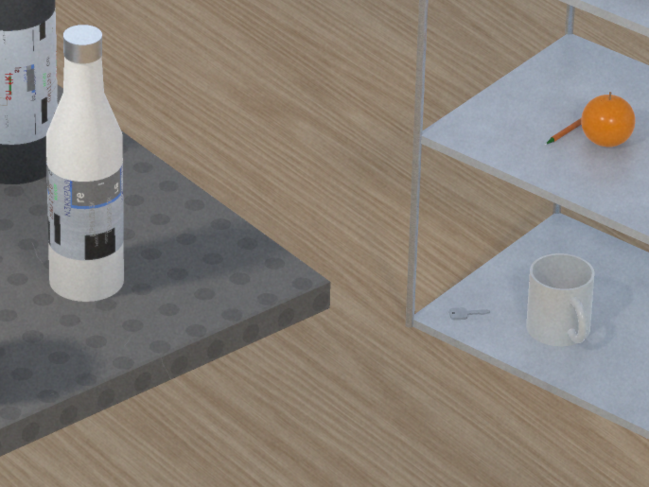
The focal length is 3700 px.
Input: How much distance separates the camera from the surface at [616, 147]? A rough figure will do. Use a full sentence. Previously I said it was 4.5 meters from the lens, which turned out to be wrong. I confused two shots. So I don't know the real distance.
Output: Measured from the camera, the surface at [616, 147] is 4.3 meters away.
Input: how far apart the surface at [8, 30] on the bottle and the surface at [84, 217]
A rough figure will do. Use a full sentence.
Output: Between the surface at [8, 30] on the bottle and the surface at [84, 217], the distance is 0.2 meters.
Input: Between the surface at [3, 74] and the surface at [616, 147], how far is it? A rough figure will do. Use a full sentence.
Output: A string stretched from the surface at [616, 147] to the surface at [3, 74] would measure 1.4 meters.
